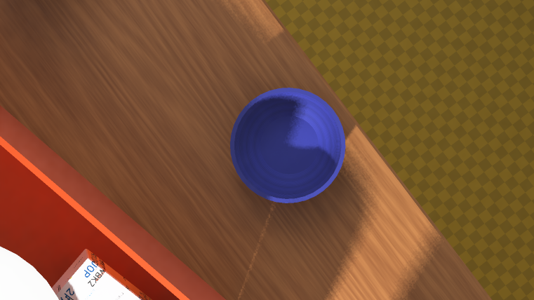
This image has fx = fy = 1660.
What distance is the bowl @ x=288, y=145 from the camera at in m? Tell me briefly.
Approximately 1.22 m.
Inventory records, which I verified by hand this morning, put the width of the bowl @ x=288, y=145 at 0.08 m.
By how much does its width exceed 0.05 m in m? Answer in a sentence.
Going by the figure you gave, it's 0.03 m.
